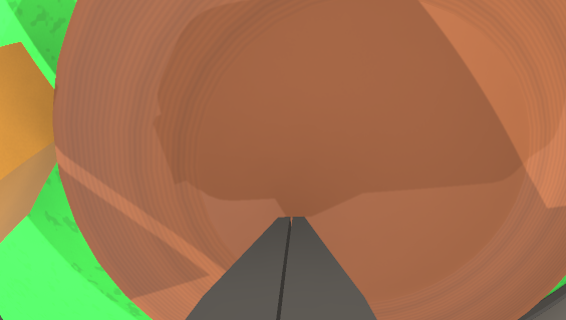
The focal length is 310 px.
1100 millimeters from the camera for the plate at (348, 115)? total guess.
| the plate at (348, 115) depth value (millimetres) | 86 |
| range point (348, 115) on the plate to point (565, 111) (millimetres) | 75 |
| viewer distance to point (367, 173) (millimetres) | 93 |
